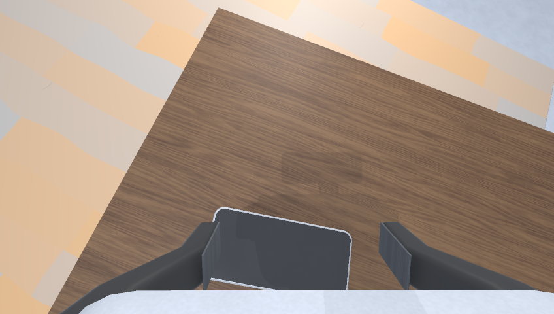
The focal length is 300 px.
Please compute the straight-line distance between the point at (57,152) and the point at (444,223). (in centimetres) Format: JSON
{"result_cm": 43.2}

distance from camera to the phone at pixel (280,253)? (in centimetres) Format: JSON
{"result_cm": 30.6}

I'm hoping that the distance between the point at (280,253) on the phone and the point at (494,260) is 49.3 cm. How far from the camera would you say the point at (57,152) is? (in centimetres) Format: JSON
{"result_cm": 32.1}

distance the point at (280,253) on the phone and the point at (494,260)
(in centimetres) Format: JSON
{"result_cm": 24.2}

